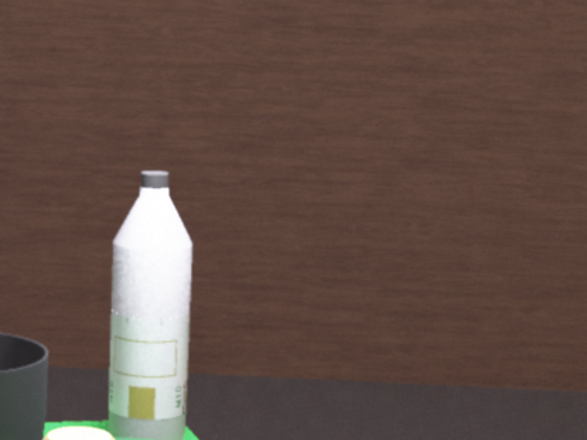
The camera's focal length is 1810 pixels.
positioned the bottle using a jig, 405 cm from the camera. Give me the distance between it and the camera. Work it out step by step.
Depth = 405.0 cm (from the question)
Answer: 405.0 cm
